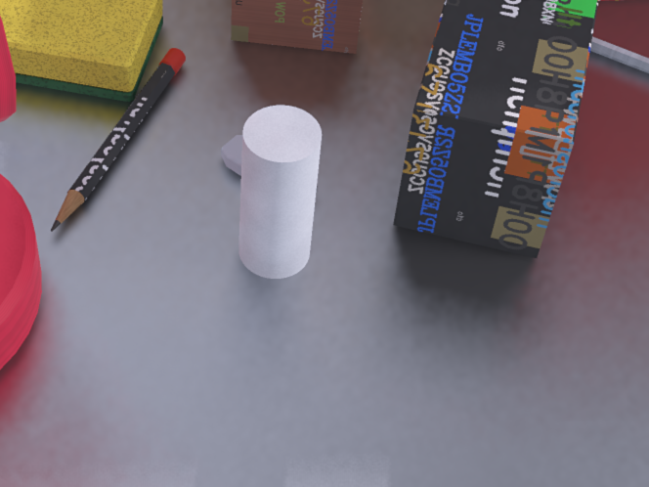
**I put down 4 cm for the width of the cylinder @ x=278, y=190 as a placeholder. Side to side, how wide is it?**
3 cm.

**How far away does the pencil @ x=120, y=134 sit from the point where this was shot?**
63 cm.

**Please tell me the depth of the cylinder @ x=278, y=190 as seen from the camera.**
54 cm.

